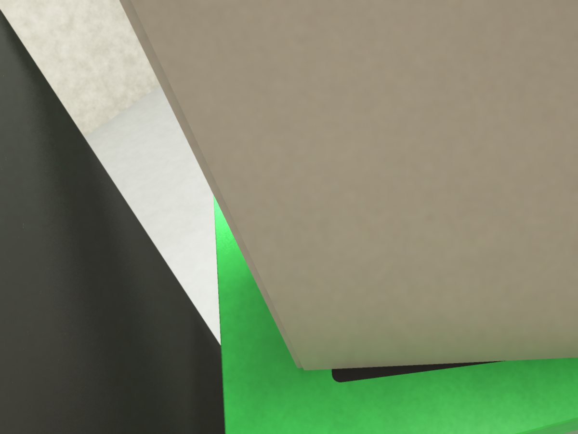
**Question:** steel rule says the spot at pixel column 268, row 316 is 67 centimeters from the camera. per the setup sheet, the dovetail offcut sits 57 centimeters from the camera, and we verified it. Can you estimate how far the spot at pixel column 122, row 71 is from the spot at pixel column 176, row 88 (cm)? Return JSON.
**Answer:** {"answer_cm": 325.5}

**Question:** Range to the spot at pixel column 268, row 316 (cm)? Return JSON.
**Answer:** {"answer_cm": 67}

